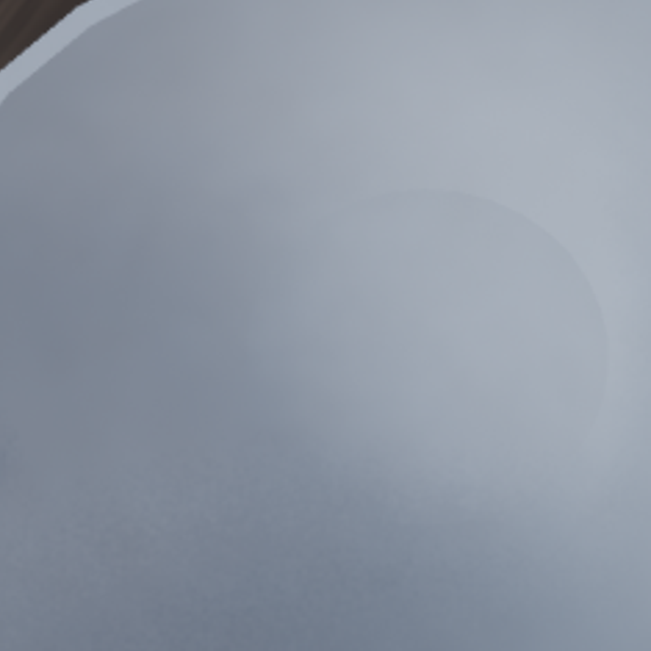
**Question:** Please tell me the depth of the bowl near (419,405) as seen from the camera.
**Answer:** approx. 28.1 cm

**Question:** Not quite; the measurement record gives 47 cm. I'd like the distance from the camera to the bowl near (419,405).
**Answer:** 47 cm

